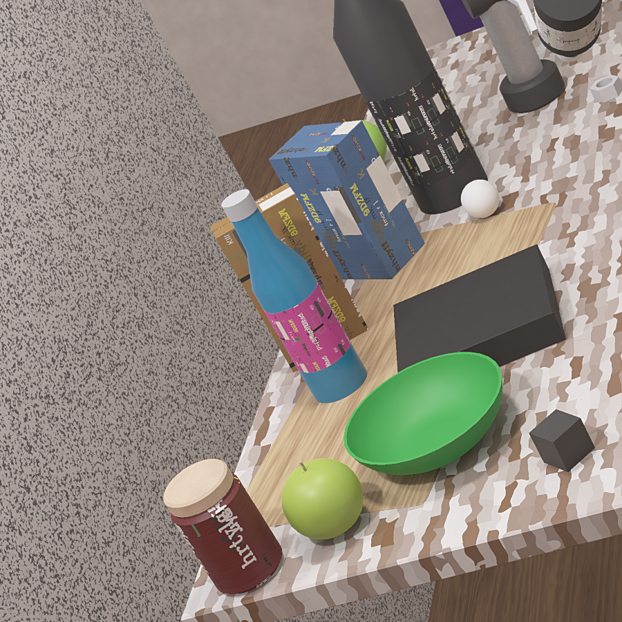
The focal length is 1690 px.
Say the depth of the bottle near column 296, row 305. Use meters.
Depth: 1.64 meters.

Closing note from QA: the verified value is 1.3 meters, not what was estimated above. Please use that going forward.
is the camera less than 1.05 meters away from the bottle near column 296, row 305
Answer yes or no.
No.

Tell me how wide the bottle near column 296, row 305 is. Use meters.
0.05 meters

